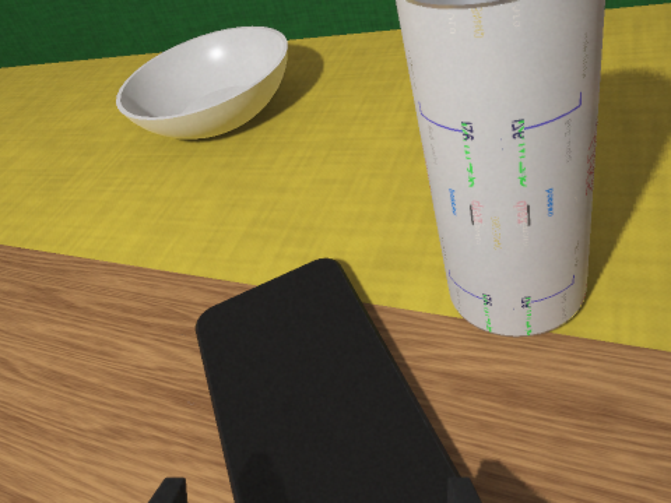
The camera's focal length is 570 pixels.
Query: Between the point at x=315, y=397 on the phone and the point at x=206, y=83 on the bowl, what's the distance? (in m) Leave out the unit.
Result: 0.3
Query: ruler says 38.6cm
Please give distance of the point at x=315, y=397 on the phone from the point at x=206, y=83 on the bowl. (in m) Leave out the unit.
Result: 0.386
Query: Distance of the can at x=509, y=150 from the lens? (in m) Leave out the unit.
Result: 0.199
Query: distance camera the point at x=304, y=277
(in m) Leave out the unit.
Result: 0.332
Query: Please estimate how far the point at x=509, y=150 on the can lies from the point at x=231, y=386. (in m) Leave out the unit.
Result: 0.178
